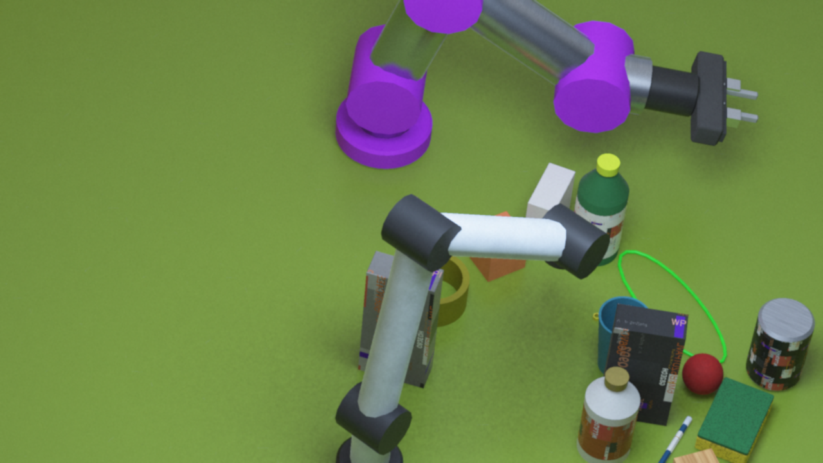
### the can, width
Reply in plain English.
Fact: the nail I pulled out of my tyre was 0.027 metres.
I'd say 0.07 metres.

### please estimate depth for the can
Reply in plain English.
3.53 metres, roughly.

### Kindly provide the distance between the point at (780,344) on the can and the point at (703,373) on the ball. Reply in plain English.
Approximately 0.11 metres.

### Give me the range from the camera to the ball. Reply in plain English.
Close to 3.55 metres.

